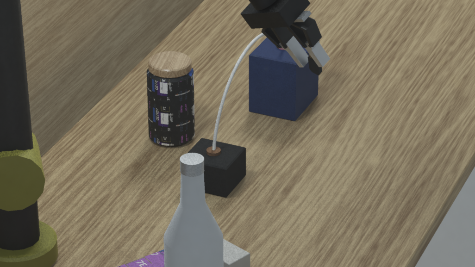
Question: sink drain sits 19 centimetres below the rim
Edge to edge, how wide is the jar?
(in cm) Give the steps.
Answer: Depth ≈ 273.0 cm
Edges: (147, 99), (194, 98)
Size in pixels = √((194 - 147)² + (99 - 98)²) = 47 px
Focal length ≈ 1720 px
True size = depth × size in pixels / focal length = 273.0 × 47 / 1720 = 7.5 cm
